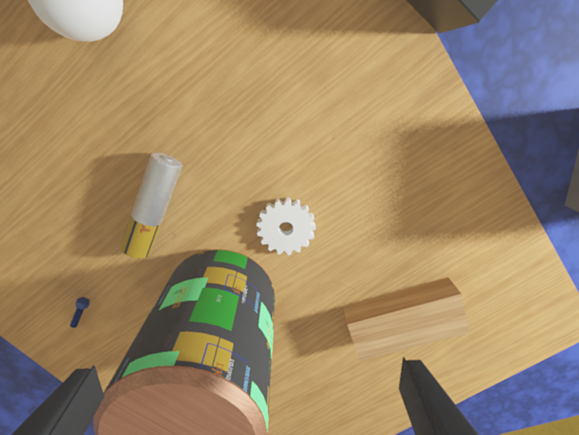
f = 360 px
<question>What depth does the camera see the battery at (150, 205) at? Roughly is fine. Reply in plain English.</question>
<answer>The camera is 21 centimeters from the battery at (150, 205).</answer>
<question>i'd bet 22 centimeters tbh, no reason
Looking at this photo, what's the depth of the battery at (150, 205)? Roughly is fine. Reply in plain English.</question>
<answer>I'd estimate 21 centimeters.</answer>
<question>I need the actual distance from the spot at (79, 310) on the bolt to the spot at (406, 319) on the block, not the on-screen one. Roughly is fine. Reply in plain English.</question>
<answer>Straight line: 23 centimeters.</answer>
